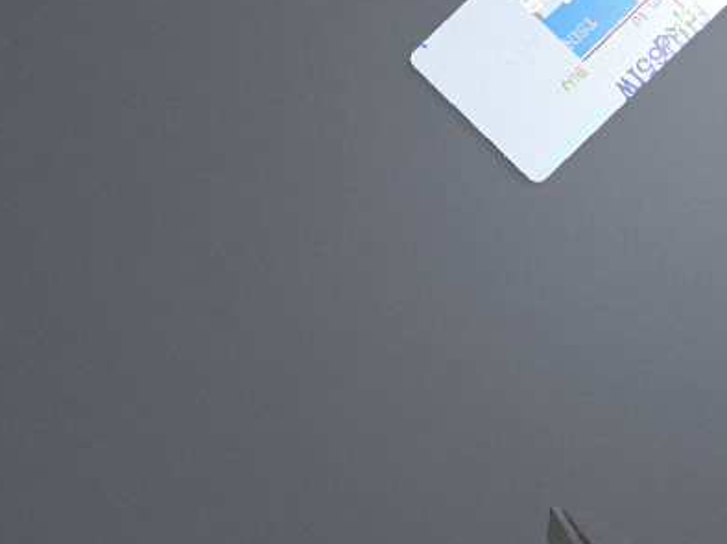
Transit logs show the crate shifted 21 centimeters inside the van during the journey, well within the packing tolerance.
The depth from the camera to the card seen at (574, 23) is 22.6 centimeters.
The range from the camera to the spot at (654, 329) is 21.5 centimeters.
